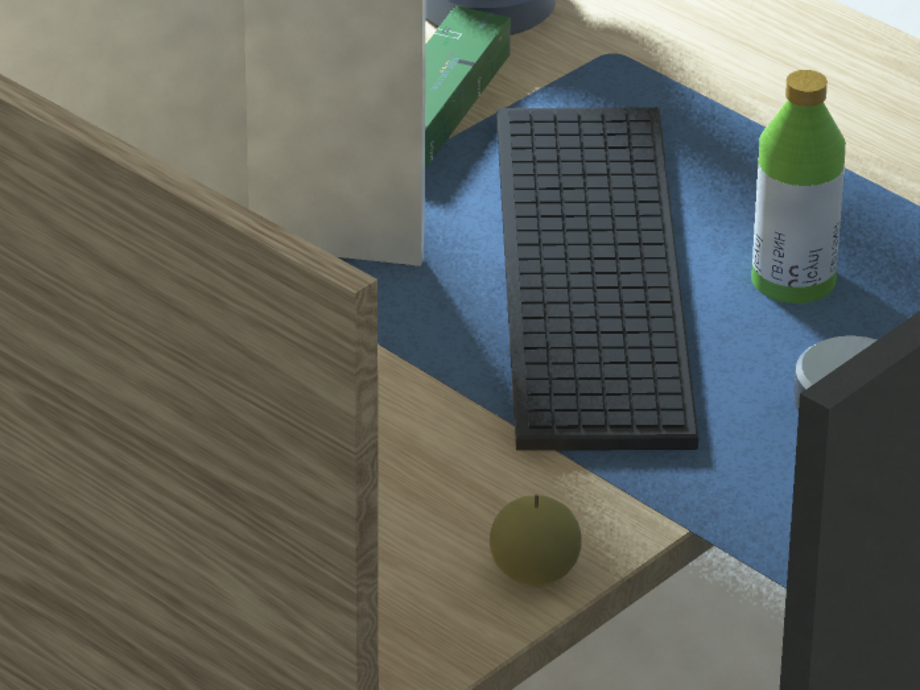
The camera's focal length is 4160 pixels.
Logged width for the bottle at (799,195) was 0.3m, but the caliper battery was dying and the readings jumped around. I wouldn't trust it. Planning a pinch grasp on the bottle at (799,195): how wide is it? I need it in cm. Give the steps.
Distance: about 307.8 cm
Edges: (758, 183), (841, 189)
Apparent size = sqrt((841 - 758)^2 + (189 - 183)^2) = 83 px
True size = distance * apparent size / focal length = 307.8 * 83 / 4160 = 6.1 cm
